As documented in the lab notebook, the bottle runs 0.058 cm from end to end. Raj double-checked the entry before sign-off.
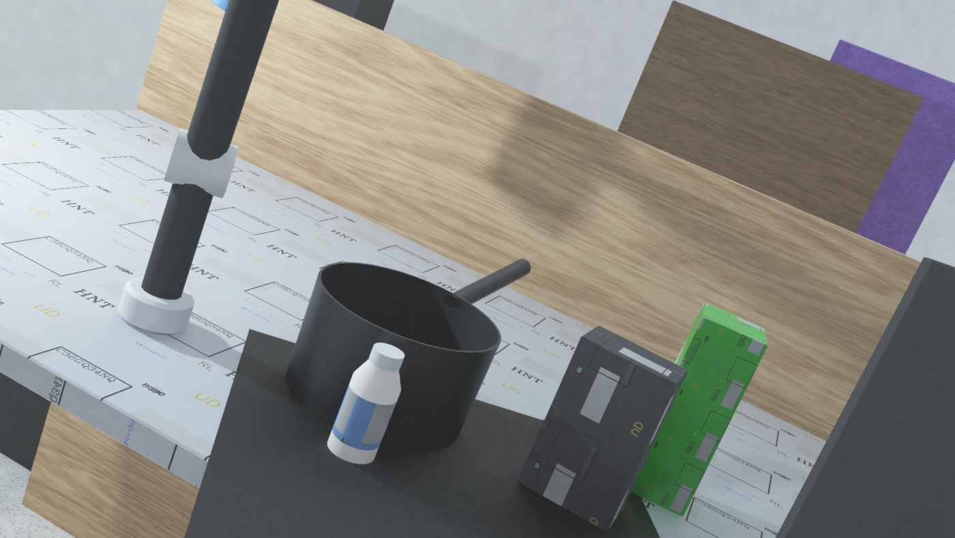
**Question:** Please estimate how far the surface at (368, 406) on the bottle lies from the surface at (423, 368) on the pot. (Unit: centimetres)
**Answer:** 7.2 cm

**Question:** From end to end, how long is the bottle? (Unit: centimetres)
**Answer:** 0.058 cm can't be right. It looks like about 11.4 cm.

